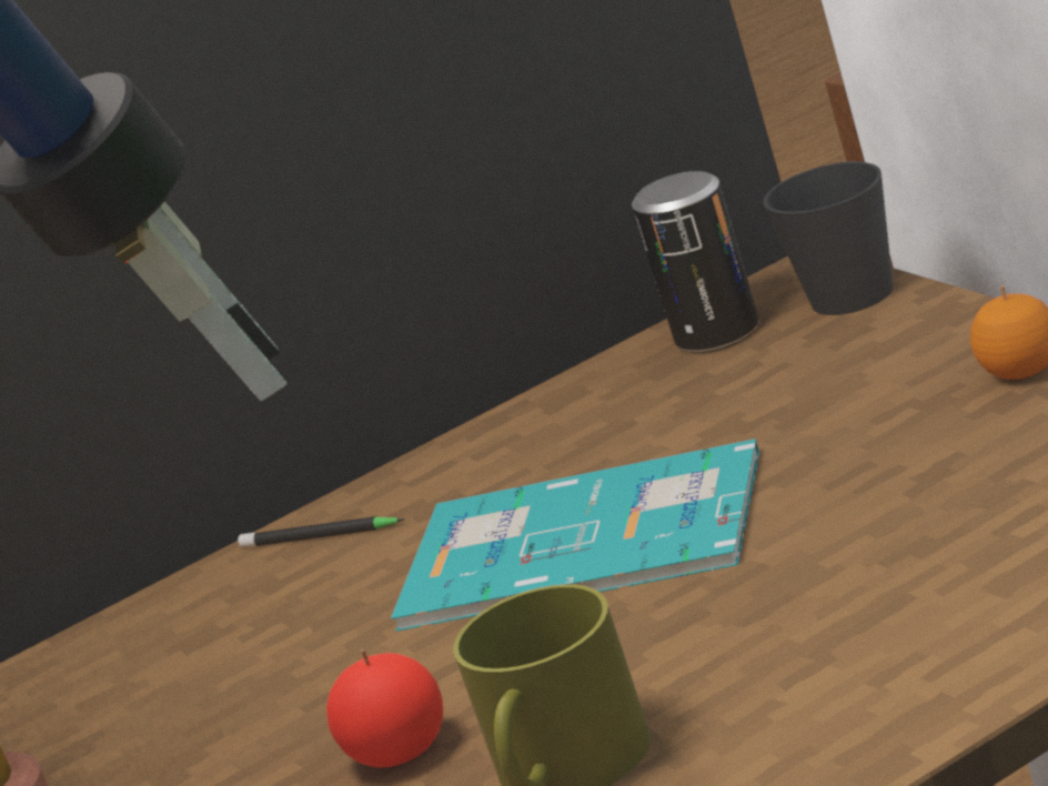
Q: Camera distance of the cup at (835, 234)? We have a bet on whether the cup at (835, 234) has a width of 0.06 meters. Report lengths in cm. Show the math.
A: Actual size: about 7.7 cm
Opposite edges: (783, 245), (888, 233)
Size in the image = sqrt((888 - 783)^2 + (245 - 233)^2) = 106 px
Focal length: about 2810 px
Distance from the camera = focal length * actual size / size in the image = 2810 * 7.7 / 106 = 204.1 cm
